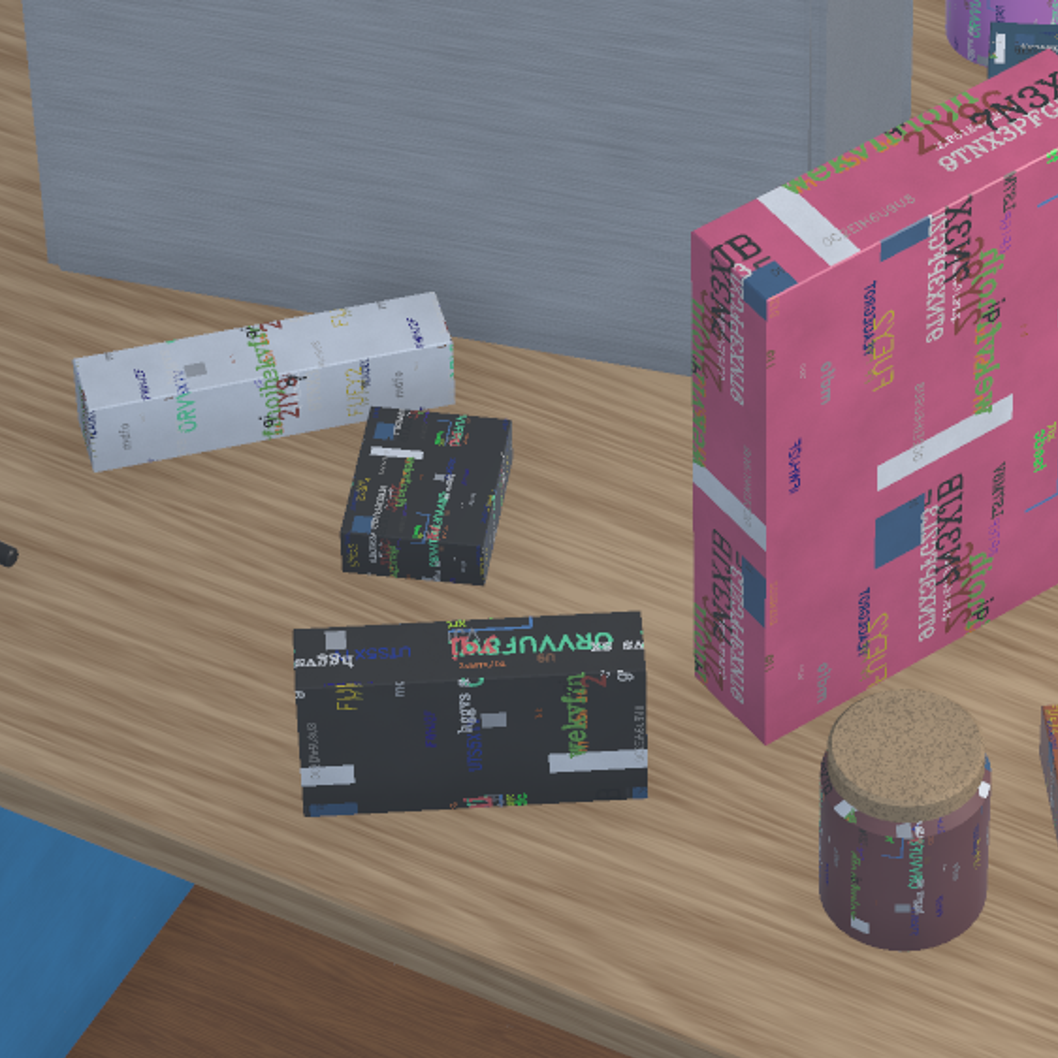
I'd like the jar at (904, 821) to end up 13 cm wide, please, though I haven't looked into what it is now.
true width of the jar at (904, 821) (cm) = 8
